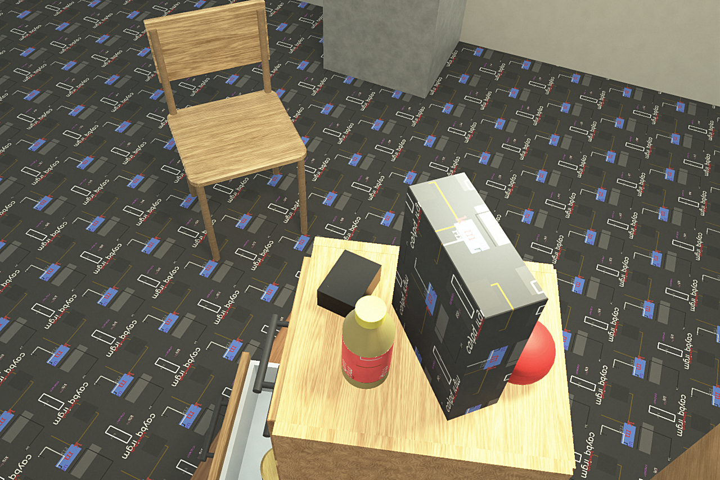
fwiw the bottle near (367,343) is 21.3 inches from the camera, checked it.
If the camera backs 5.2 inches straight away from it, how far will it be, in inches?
It works out to 26.5 inches.
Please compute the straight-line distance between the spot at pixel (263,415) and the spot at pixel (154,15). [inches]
I get 112.6 inches.
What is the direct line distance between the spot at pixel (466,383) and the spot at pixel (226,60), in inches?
Straight line: 70.3 inches.
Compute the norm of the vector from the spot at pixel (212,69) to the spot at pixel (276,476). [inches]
62.4 inches
